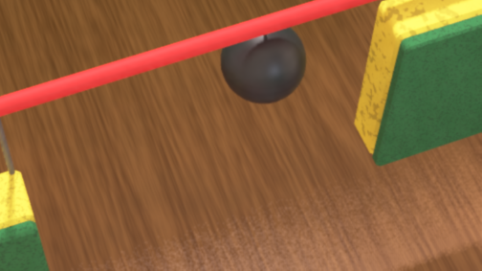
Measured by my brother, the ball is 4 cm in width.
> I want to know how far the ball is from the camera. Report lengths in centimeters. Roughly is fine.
~52 cm
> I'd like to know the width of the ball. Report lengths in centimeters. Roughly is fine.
4 cm
